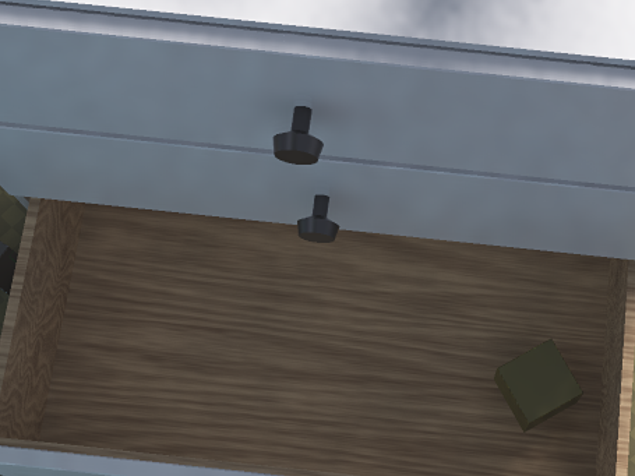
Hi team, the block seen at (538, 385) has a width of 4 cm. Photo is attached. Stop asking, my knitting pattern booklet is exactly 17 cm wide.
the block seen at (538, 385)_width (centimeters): 4
